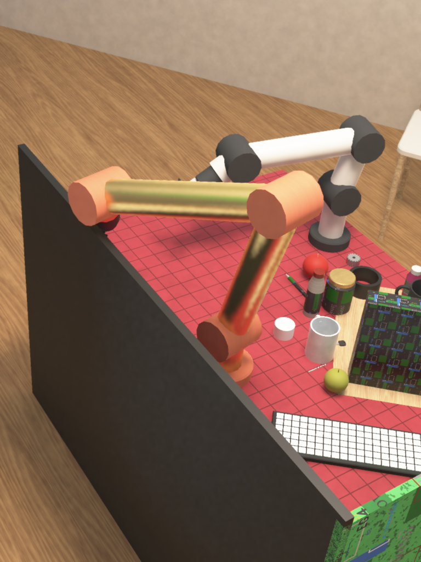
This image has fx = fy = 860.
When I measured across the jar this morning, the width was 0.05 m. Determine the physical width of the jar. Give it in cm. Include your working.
Physical size: about 5.0 cm (as stated)
So the width is 5.0 cm.
